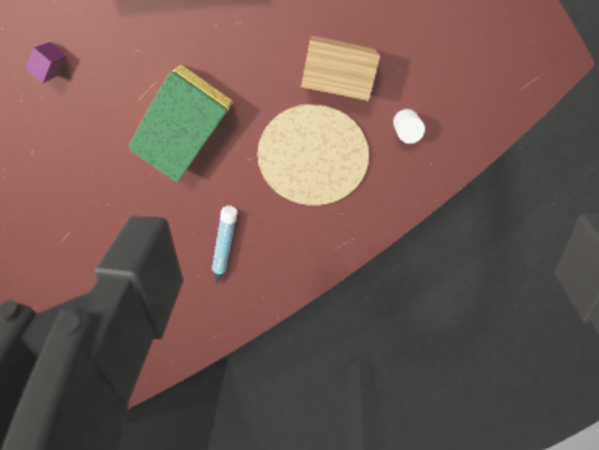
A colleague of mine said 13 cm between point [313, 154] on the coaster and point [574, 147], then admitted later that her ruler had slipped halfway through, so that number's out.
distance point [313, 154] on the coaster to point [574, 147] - 108.1 cm
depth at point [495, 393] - 187.9 cm
